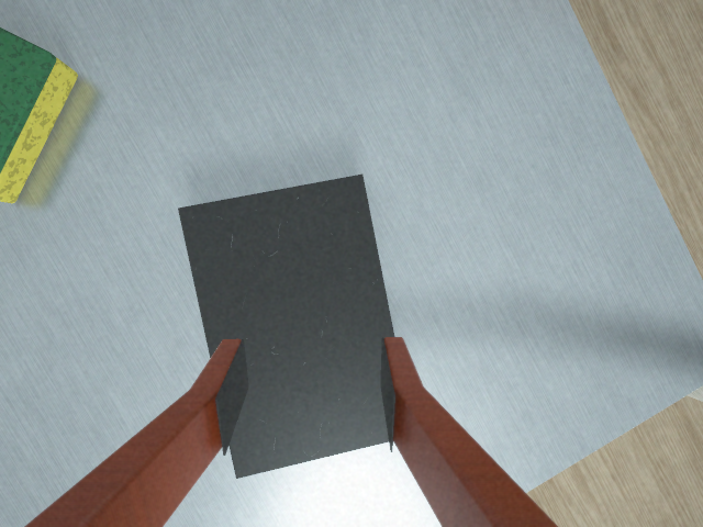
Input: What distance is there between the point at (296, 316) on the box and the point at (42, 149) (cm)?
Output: 18.5 centimeters
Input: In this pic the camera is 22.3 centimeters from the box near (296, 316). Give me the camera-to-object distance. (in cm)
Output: 22.3 centimeters
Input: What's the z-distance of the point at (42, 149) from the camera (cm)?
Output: 23.5 centimeters
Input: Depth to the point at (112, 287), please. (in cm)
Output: 24 centimeters
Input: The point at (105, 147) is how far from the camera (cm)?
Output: 23.8 centimeters
